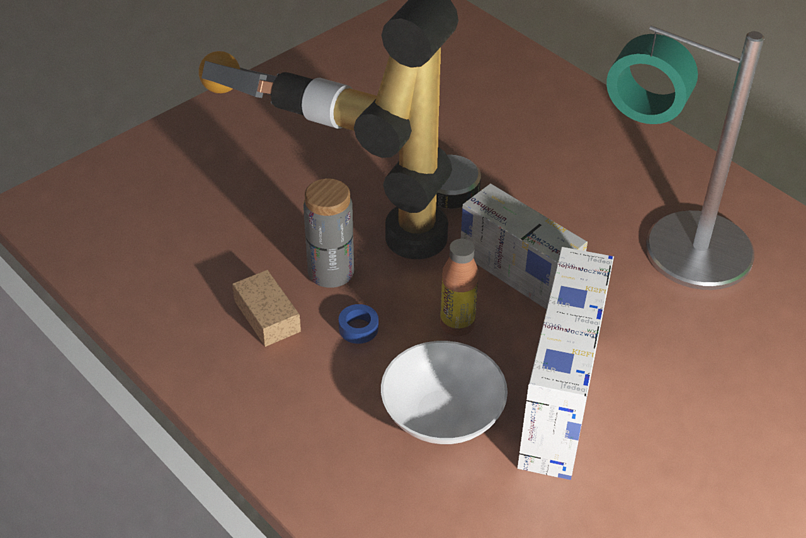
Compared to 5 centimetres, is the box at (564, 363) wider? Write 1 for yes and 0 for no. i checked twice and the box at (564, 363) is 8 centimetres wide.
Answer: 1
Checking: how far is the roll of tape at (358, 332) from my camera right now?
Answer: 196 centimetres
